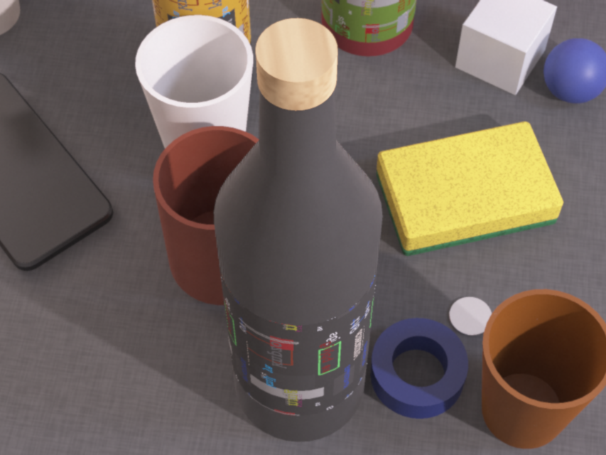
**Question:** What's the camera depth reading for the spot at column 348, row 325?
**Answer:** approx. 56 centimetres

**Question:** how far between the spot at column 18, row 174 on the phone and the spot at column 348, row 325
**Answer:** approx. 29.3 centimetres

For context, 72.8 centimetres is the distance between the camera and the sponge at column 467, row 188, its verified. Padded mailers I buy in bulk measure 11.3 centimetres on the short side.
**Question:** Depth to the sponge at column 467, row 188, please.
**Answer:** 72.8 centimetres

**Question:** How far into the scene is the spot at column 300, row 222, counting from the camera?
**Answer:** approx. 49 centimetres

